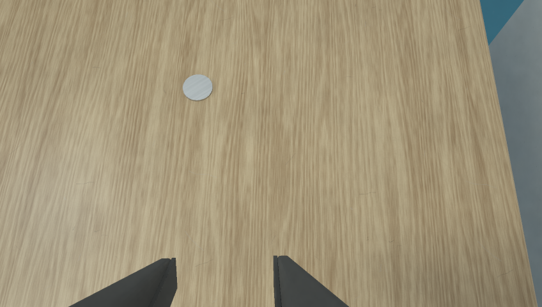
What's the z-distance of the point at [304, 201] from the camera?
277 millimeters
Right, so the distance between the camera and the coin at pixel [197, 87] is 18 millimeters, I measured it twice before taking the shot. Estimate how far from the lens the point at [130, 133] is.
293 millimeters
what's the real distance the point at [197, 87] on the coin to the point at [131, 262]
122 millimeters
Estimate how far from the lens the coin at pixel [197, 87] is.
18 millimeters can't be right. It looks like about 305 millimeters.
